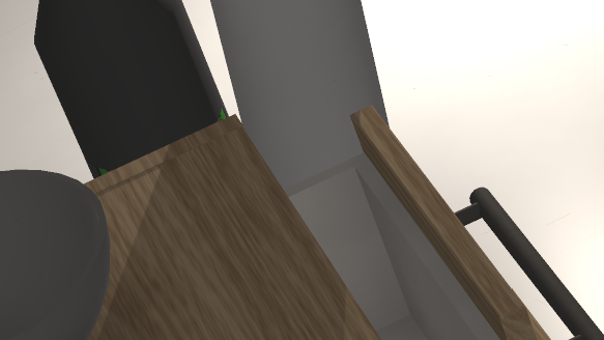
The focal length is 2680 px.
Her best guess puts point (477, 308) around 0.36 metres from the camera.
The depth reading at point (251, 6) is 1.34 metres.
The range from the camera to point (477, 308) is 1.175 metres.
